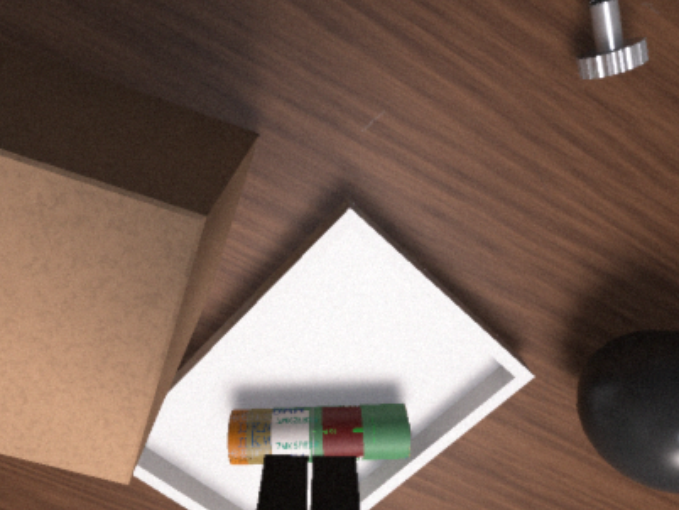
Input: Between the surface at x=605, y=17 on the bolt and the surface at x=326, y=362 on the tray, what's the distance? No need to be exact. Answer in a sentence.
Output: Measured point to point, the surface at x=605, y=17 on the bolt and the surface at x=326, y=362 on the tray are 15 centimeters apart.
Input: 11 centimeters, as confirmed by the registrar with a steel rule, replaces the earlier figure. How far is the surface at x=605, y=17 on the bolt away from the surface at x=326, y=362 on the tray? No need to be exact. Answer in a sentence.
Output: A straight line from the surface at x=605, y=17 on the bolt to the surface at x=326, y=362 on the tray would be 11 centimeters long.
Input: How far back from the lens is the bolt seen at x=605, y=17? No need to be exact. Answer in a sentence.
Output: The camera depth at the bolt seen at x=605, y=17 is 11 centimeters.
